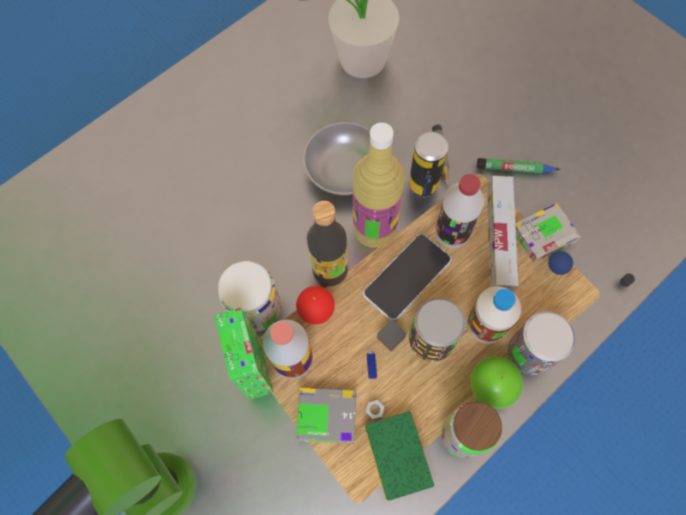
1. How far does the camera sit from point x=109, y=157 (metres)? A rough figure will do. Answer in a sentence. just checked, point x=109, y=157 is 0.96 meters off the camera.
It's 0.96 meters.
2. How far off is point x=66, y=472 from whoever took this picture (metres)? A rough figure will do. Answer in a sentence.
That's 1.36 meters.
